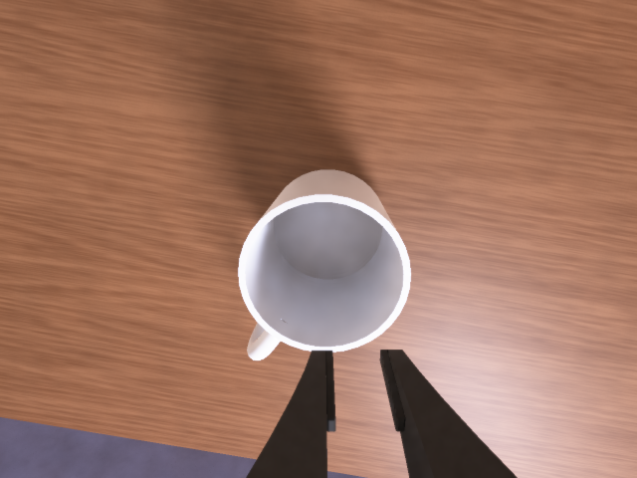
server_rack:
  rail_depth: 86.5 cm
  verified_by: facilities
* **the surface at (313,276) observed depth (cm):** 23.4
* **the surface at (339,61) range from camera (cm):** 19.6
